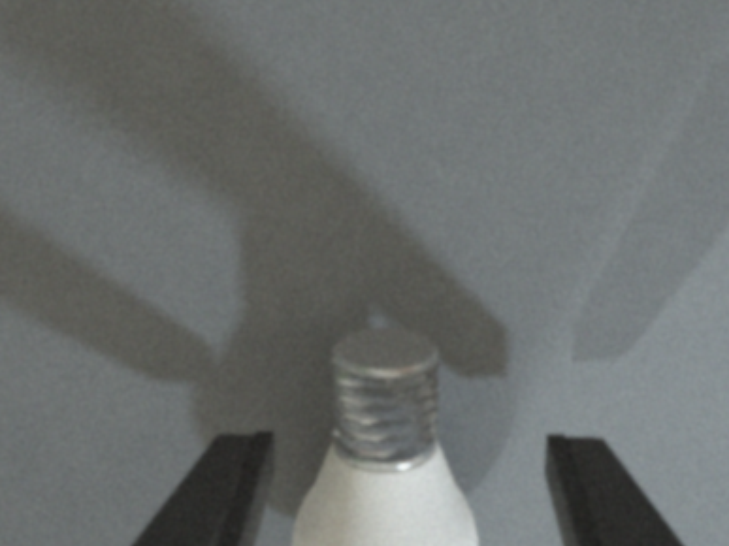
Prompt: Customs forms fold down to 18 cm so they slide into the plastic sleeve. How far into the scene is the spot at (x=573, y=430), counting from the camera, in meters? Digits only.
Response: 0.132

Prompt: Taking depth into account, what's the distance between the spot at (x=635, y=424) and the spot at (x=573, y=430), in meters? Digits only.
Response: 0.009

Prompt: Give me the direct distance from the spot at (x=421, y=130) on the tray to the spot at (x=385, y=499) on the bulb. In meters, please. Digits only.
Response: 0.048

